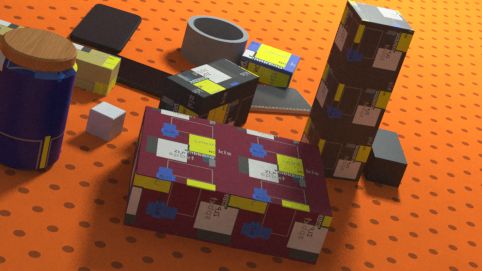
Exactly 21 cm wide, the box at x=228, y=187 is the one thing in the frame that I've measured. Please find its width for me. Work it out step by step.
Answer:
True size = 21.0 cm (as stated)
No estimate is needed, so the answer is 21.0 cm.
